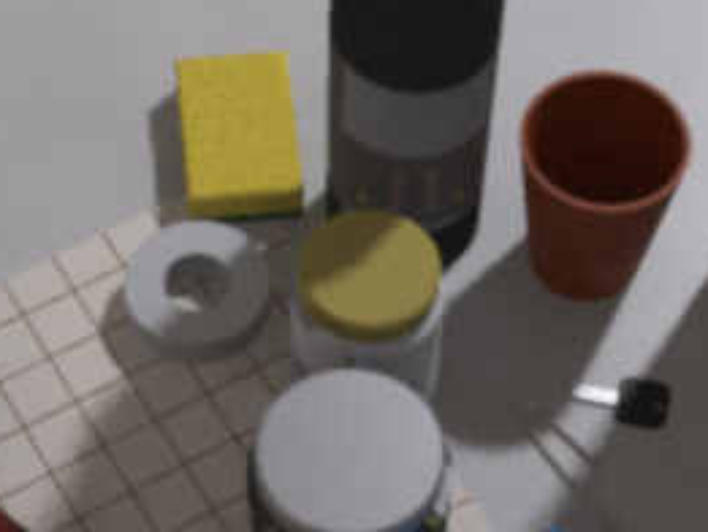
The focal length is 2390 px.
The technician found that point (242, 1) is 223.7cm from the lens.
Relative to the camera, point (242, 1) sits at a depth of 223.7cm.
